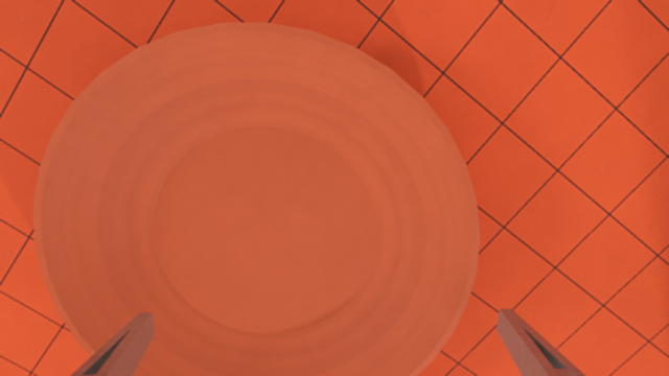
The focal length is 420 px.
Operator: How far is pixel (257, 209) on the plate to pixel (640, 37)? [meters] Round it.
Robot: 0.18 metres.
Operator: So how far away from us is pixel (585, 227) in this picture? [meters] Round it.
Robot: 0.2 metres.
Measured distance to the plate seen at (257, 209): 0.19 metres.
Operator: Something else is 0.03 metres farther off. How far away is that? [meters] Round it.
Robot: 0.22 metres.
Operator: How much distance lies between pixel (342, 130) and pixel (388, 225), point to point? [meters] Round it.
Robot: 0.05 metres.
